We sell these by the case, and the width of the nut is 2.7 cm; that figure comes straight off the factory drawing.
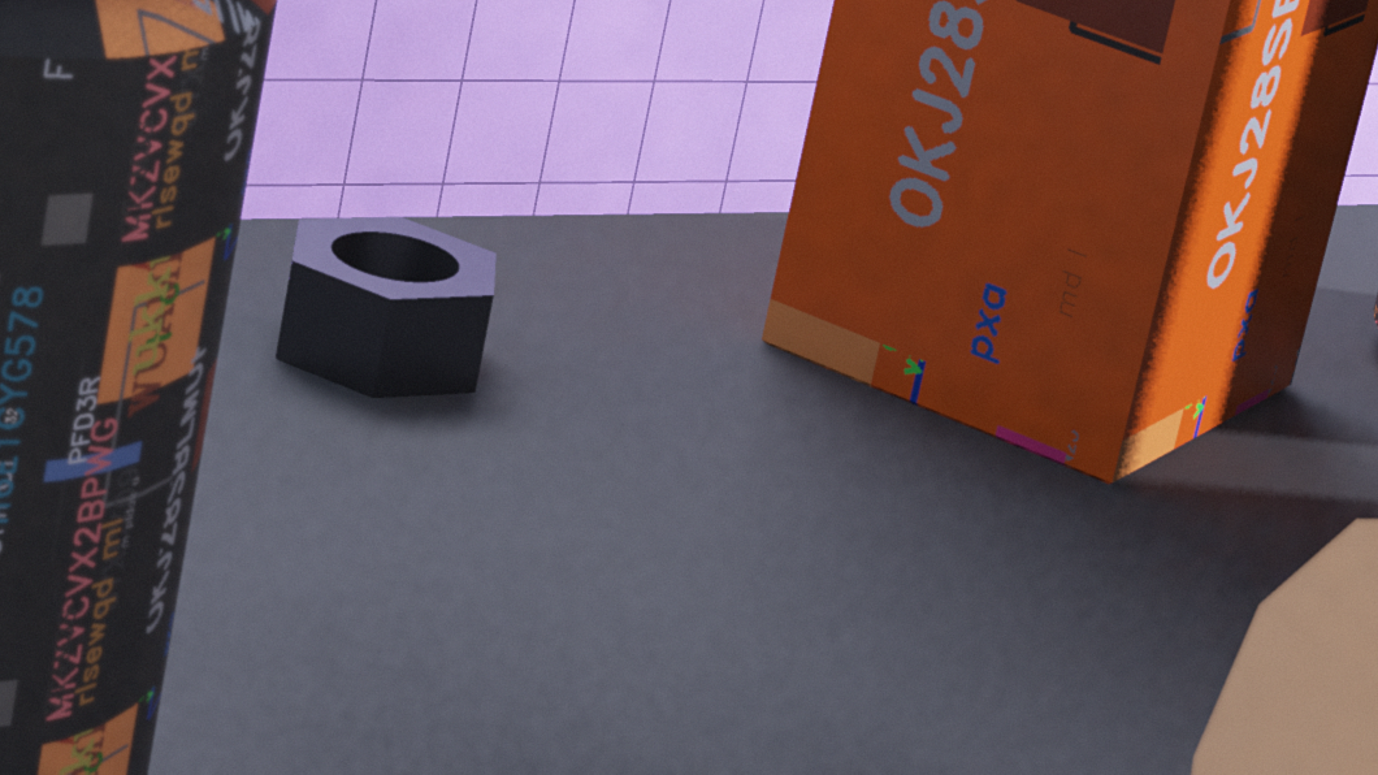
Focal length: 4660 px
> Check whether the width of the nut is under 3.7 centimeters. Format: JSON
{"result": true}
